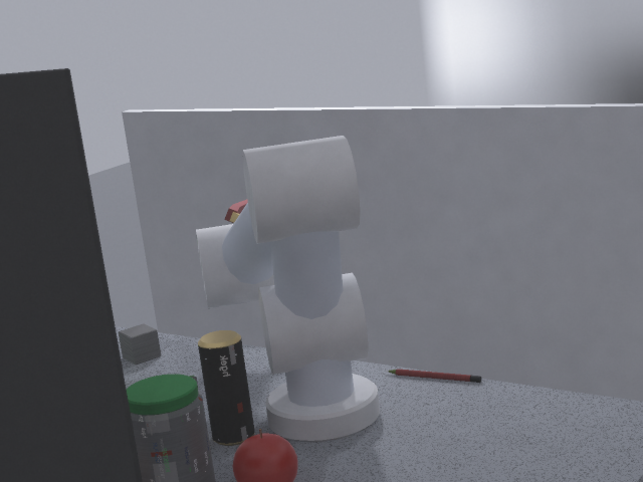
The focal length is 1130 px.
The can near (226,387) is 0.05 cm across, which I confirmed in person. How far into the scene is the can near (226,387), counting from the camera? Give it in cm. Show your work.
0.05 cm can't be right, so I'll go by the picture.
Physical size ≈ 5.1 cm
Edges: (205, 391), (247, 385)
Size in pixels = √((247 − 205)² + (391 − 385)²) = 42 px
Distance from the camera = focal length × physical size ÷ size in pixels = 1130 × 5.1 ÷ 42 = 137.2 cm
